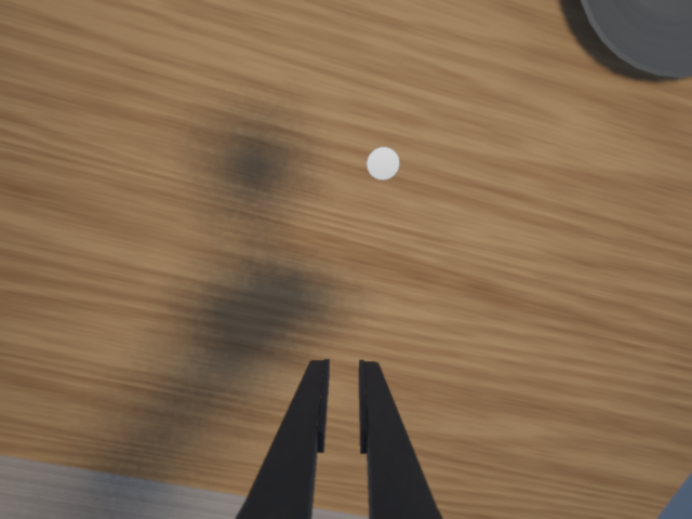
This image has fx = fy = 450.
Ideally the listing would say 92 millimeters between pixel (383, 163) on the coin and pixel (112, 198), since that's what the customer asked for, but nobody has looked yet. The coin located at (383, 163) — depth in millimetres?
323
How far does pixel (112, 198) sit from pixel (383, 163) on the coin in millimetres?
198
